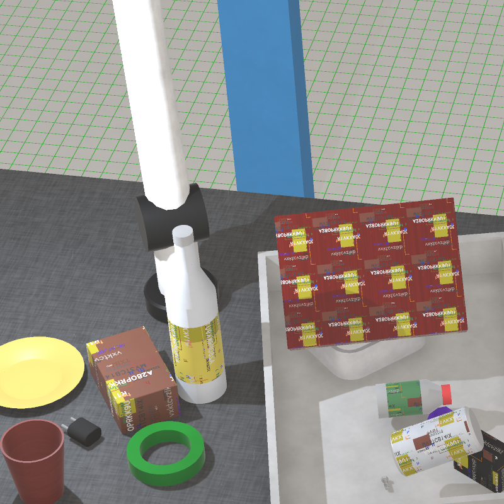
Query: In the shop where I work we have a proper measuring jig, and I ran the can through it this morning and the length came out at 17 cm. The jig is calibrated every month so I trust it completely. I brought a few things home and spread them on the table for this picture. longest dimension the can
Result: It's 17 cm long.
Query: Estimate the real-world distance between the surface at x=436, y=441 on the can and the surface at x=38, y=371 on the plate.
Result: It comes to 91 cm.
